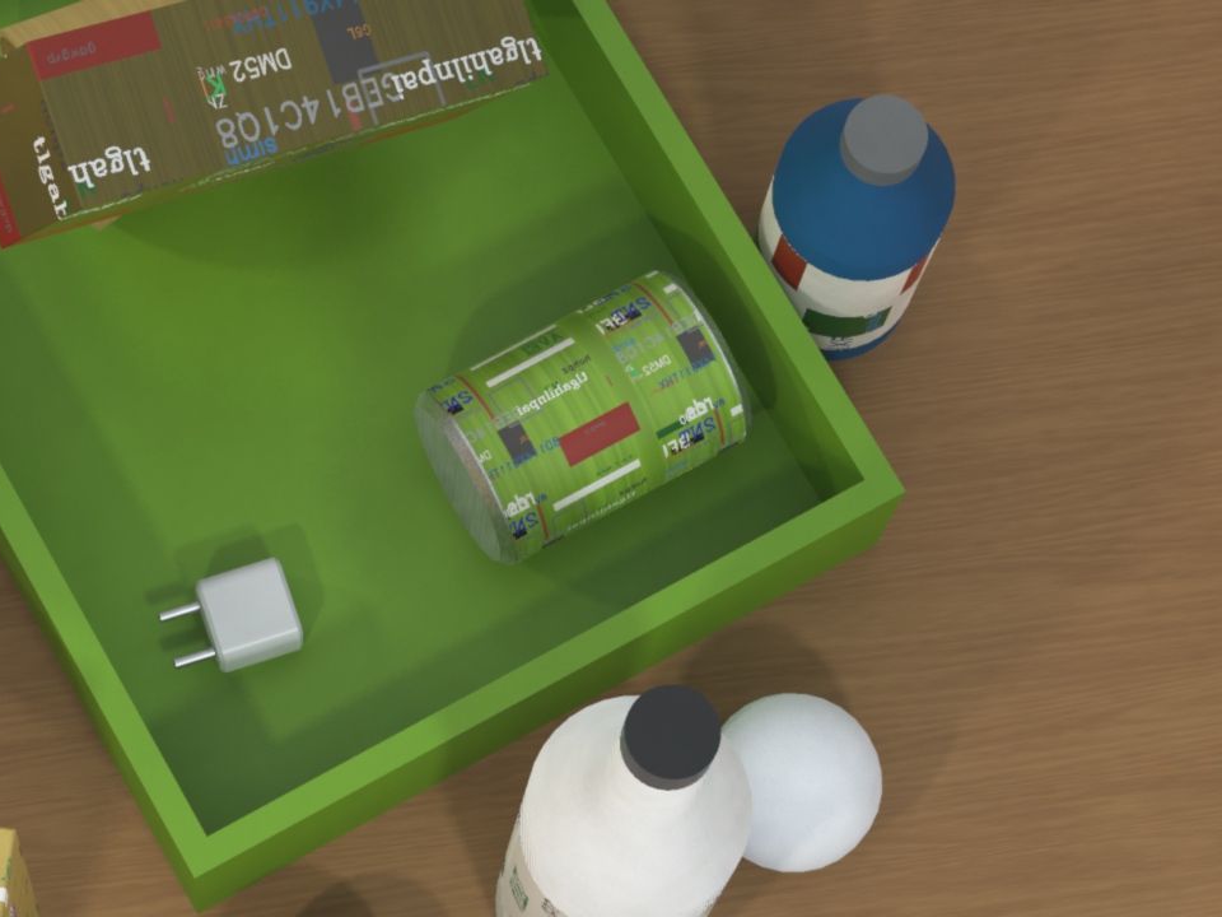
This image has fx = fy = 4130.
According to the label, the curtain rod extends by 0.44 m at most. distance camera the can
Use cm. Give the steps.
Real span ≈ 12.1 cm
Opposite edges: (445, 490), (724, 342)
Apparent span = √((724 − 445)² + (490 − 342)²) = 316 px
Depth = focal length × real span ÷ apparent span = 4130 × 12.1 ÷ 316 = 158.1 cm
